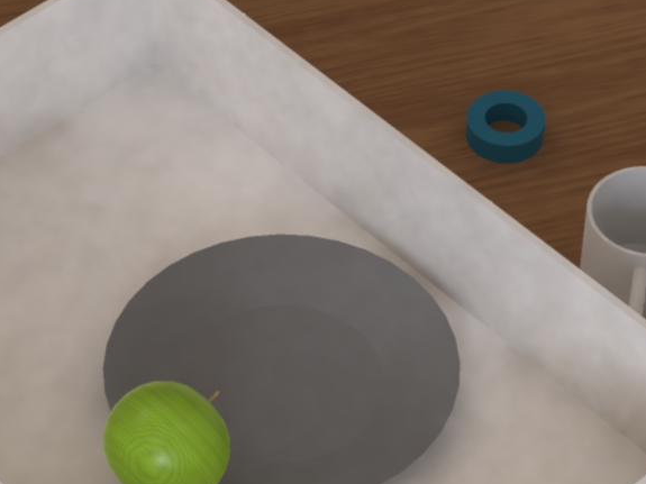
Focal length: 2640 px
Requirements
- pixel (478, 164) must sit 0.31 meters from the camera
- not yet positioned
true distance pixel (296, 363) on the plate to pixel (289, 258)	0.09 meters.
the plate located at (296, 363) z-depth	1.84 meters.
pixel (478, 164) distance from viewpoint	1.99 meters.
